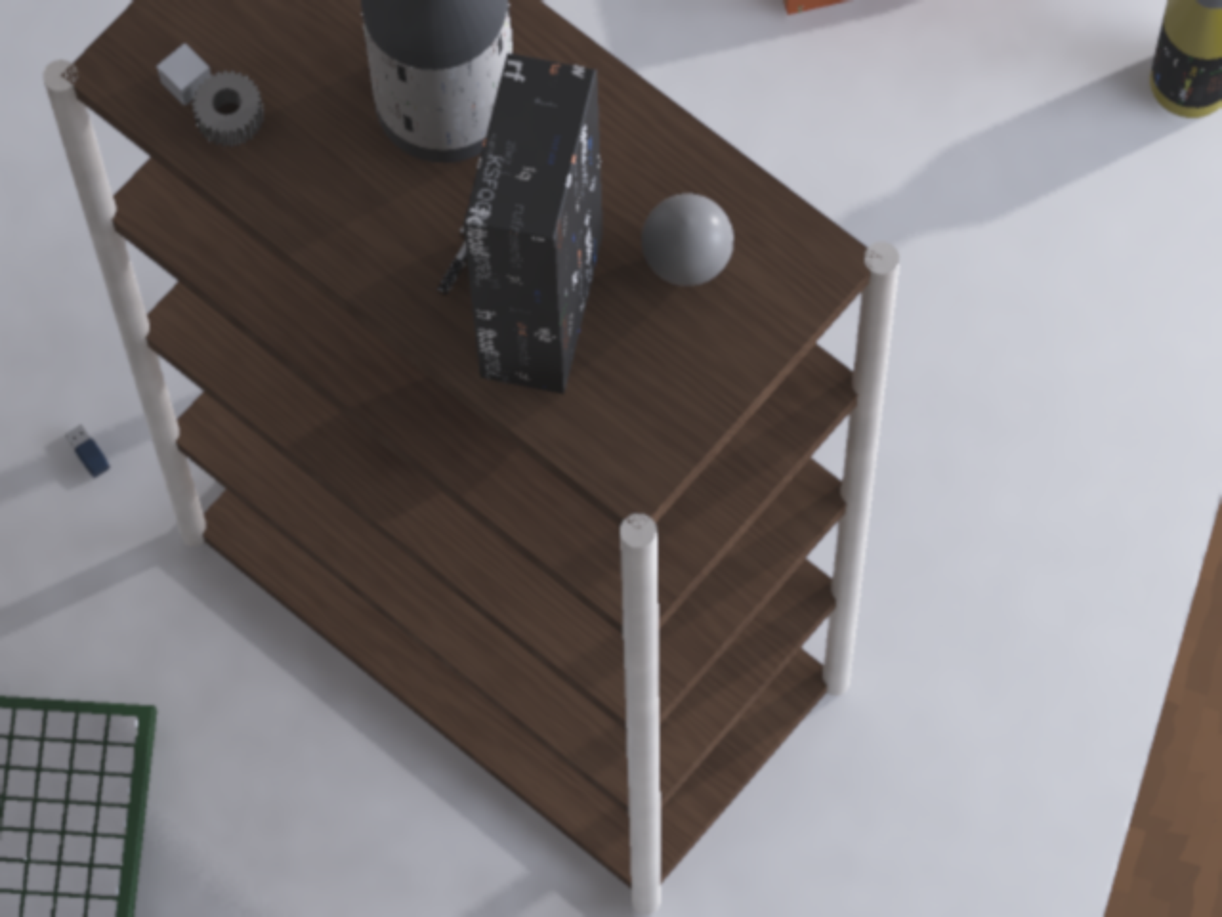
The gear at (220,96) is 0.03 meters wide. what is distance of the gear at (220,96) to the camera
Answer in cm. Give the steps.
Real span = 3.0 cm, as given
Edges: (193, 108), (262, 108)
Span in pixels = 262 - 193 = 69 px
Focal length ~ 4450 px
Depth = focal length * real span / span in pixels = 4450 * 3.0 / 69 = 193.5 cm
